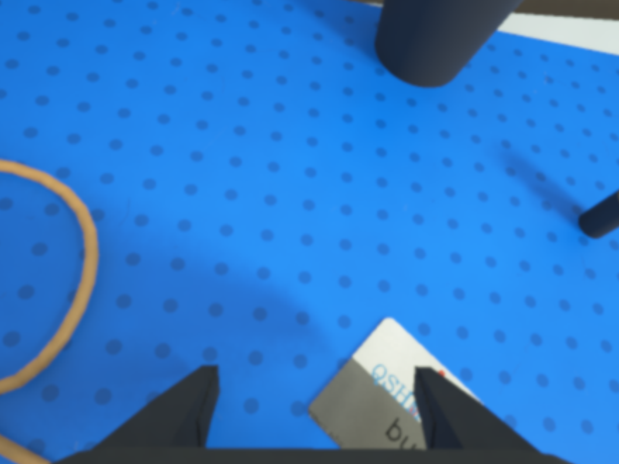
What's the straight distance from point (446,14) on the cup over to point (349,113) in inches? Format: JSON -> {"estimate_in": 2.5}
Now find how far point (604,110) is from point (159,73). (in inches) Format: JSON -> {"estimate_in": 10.1}
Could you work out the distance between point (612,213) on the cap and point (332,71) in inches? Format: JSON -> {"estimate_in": 6.2}
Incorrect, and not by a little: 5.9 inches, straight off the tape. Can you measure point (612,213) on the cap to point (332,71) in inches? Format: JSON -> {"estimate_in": 5.9}
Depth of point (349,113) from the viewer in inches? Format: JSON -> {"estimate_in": 9.5}
